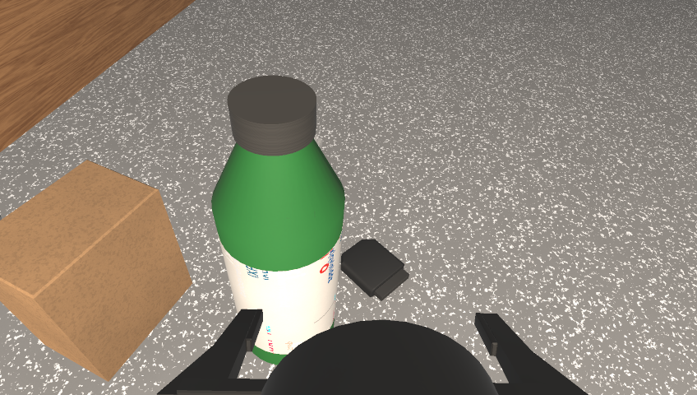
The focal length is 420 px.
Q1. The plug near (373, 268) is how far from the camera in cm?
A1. 27.2

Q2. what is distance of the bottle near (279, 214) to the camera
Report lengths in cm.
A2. 15.3

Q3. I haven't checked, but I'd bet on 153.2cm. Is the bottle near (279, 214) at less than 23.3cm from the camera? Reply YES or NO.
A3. YES

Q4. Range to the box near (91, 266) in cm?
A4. 18.3

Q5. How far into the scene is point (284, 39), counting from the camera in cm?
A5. 50.7

